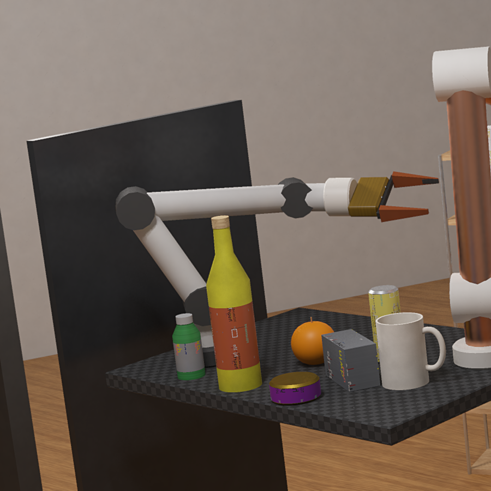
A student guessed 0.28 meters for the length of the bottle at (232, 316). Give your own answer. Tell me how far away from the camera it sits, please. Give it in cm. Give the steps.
Actual size ≈ 30.6 cm
Edges: (219, 216), (241, 391)
Apparent size = √((241 − 219)² + (391 − 216)²) = 176 px
Focal length ≈ 1510 px
Distance from the camera = focal length × actual size ÷ apparent size = 1510 × 30.6 ÷ 176 = 262.5 cm
